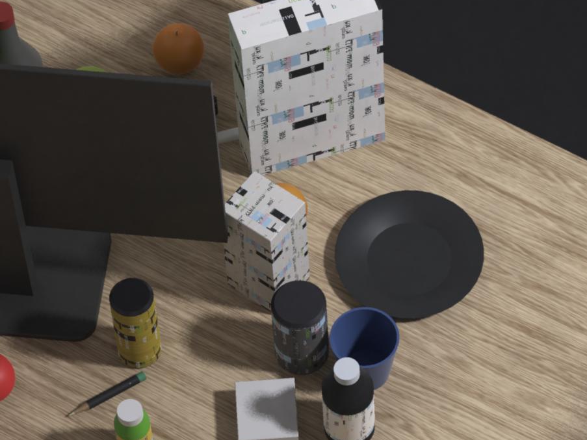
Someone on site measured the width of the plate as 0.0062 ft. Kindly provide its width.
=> 0.0062 ft can't be right. It looks like about 0.6 ft.
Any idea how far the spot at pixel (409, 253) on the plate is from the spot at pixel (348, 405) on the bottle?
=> approximately 1 ft
